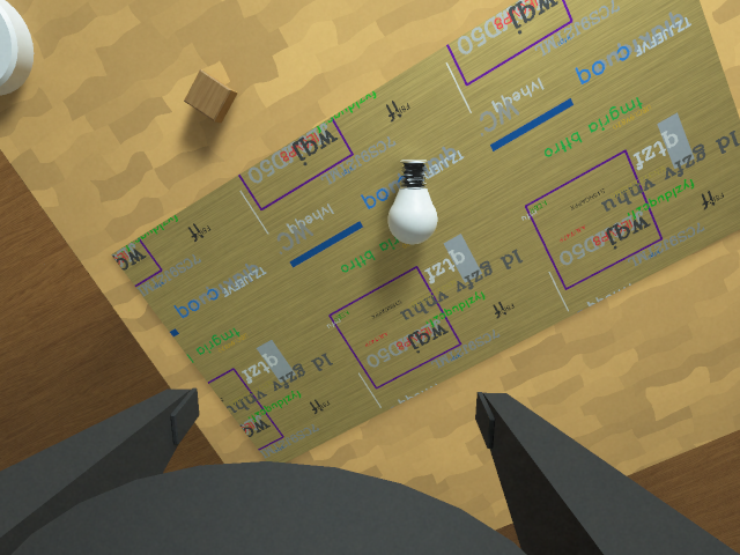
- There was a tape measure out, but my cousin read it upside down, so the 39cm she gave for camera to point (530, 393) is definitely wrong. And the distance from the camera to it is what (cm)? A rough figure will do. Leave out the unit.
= 51
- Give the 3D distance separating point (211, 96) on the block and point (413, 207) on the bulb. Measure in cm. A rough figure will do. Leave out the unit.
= 21
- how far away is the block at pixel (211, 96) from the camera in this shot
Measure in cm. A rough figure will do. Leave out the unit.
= 40
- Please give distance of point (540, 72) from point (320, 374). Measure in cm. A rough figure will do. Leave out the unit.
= 38
